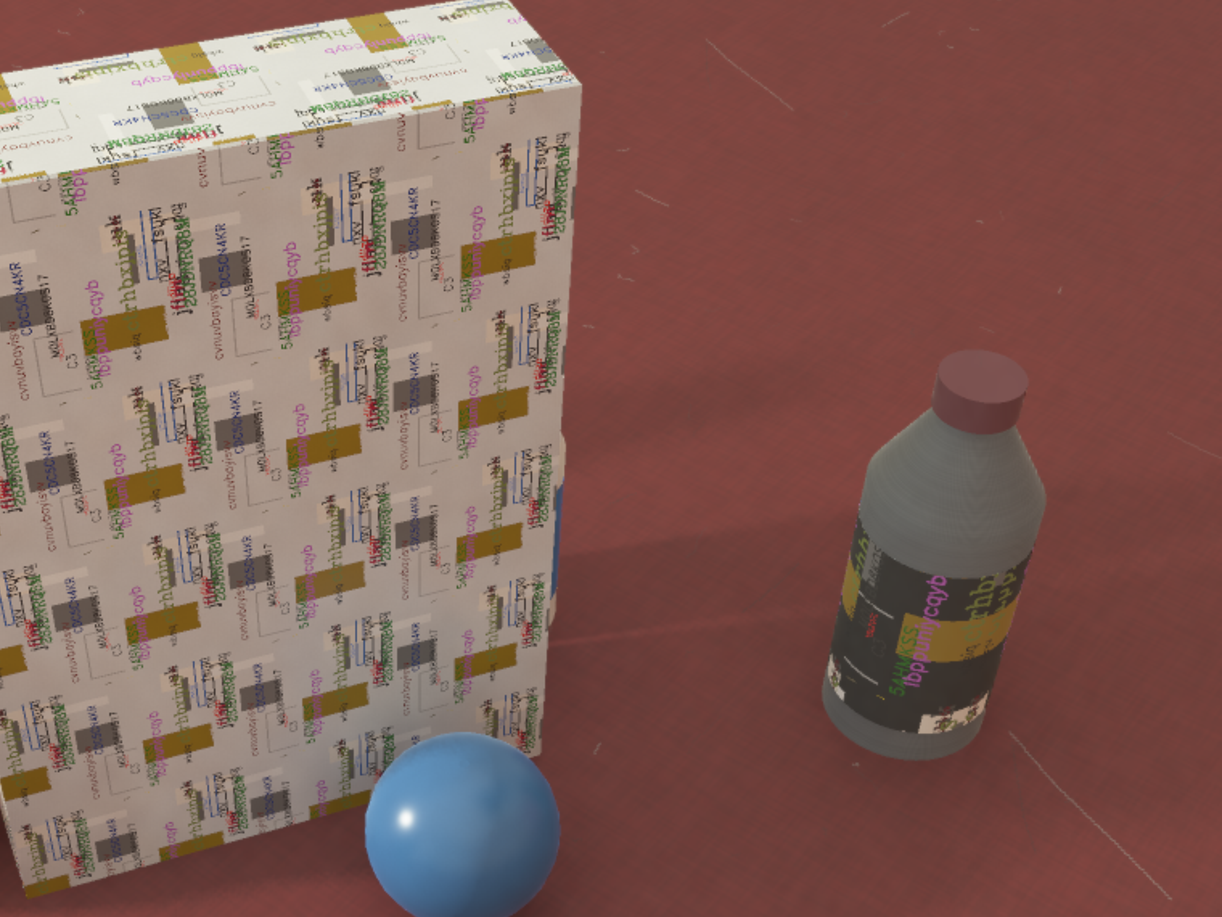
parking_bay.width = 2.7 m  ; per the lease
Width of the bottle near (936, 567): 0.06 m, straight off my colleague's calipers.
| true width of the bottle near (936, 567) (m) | 0.06 |
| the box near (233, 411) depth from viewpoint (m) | 0.56 |
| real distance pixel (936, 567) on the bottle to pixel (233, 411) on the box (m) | 0.25 |
